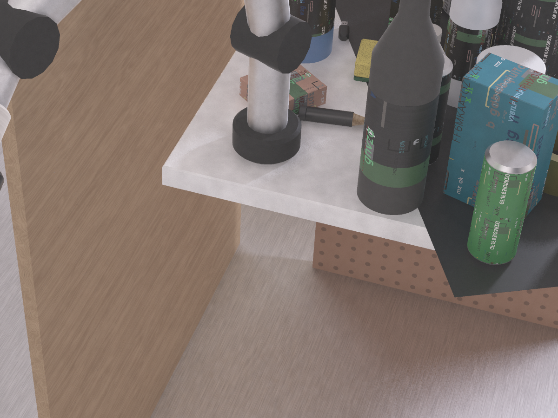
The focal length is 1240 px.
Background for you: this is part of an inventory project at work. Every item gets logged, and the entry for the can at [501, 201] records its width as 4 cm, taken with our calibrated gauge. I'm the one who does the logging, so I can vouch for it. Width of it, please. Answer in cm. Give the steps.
Real span ≈ 4.0 cm (your figure)
Answer: 4.0 cm
